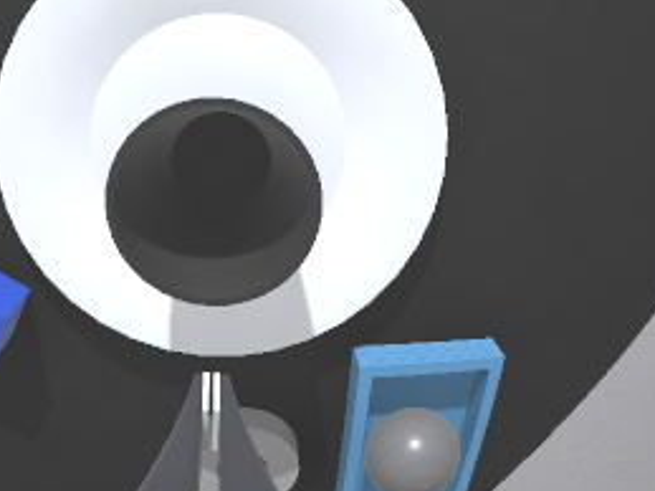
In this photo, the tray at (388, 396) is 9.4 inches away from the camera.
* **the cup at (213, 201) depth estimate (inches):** 7.6
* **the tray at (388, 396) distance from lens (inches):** 9.4
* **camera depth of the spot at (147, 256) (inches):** 5.7
